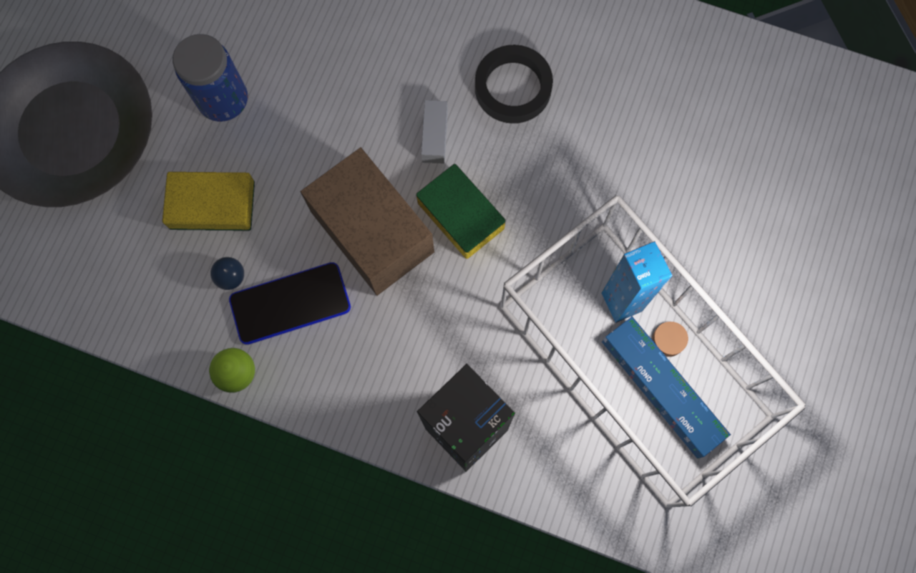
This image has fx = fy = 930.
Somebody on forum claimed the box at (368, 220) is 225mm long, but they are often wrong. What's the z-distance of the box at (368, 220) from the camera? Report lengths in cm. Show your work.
Actual size ≈ 16.4 cm
Edges: (329, 169), (409, 271)
Size in pixels = √((409 - 329)² + (271 - 169)²) = 130 px
Distance = focal length · actual size / size in pixels = 930 · 16.4 / 130 = 117.3 cm
